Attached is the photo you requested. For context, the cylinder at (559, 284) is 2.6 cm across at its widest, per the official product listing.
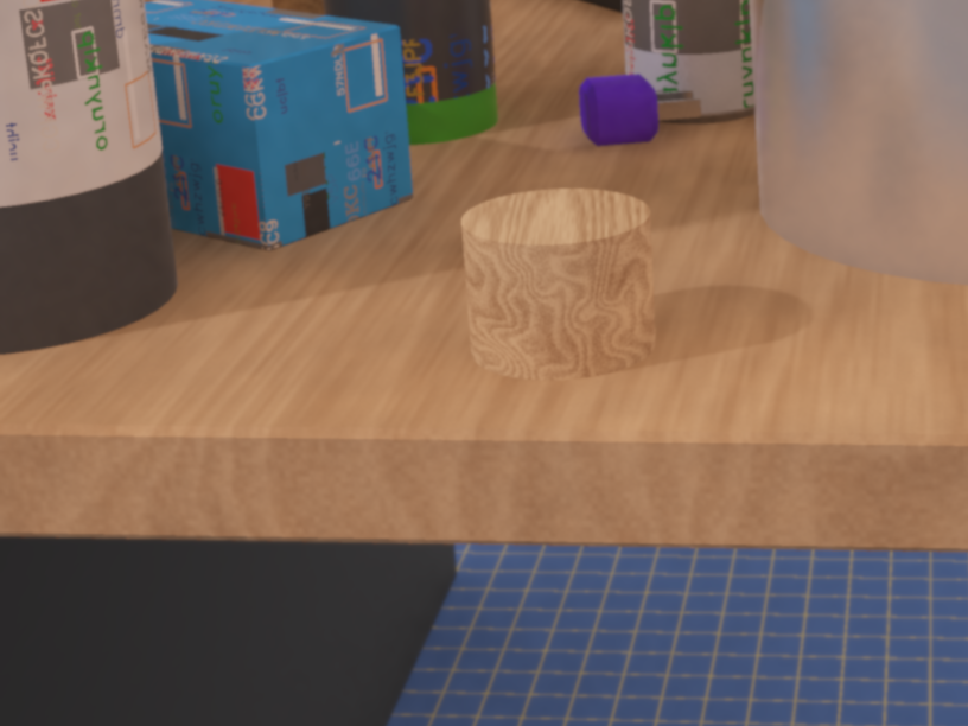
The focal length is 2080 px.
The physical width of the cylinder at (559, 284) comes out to 2.6 cm.
